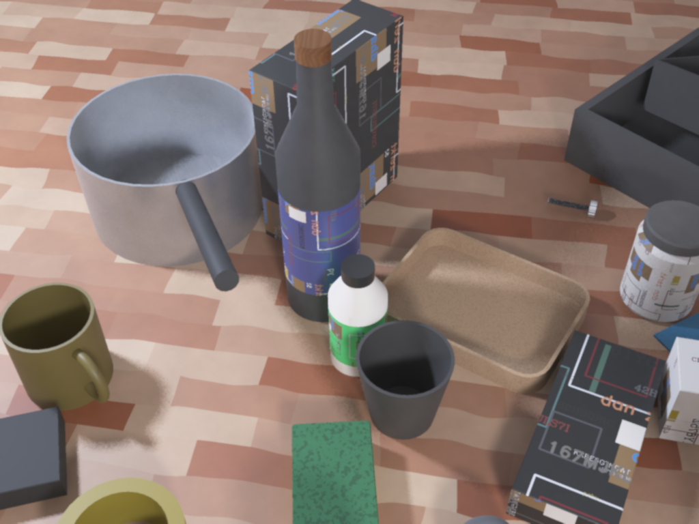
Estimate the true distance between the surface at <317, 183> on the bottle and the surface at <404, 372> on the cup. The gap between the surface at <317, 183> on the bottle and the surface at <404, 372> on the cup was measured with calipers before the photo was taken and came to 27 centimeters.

27 centimeters

